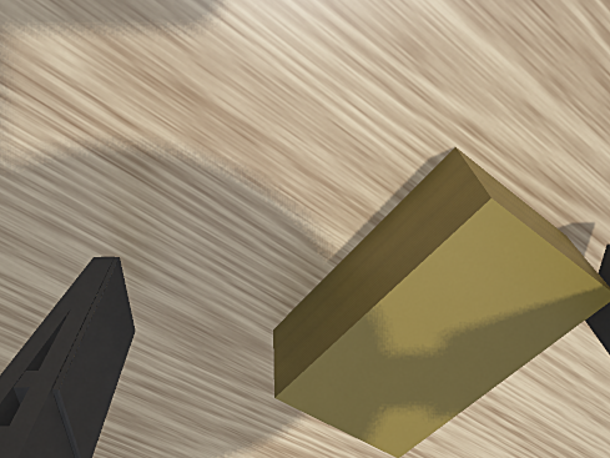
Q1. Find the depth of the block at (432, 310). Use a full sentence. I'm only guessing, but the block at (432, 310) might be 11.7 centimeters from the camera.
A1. In camera coordinates, the block at (432, 310) has a depth of 9.4 centimeters.

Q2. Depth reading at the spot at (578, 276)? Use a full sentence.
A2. The distance from the camera to the spot at (578, 276) is 9.2 centimeters.

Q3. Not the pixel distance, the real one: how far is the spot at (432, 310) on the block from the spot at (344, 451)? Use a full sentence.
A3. As the crow flies, the spot at (432, 310) on the block to the spot at (344, 451) is 6.6 centimeters.

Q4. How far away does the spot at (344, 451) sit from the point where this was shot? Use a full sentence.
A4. The distance between the lens and the spot at (344, 451) is 14.3 centimeters.

